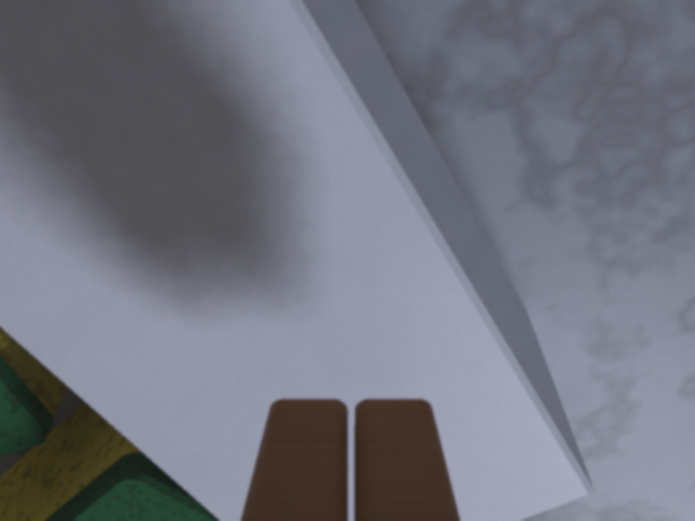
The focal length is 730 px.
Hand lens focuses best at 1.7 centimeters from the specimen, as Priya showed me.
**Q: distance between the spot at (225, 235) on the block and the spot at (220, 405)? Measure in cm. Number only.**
2.8

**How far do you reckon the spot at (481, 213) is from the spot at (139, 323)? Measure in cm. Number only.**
7.4

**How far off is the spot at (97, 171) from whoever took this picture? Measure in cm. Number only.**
8.1

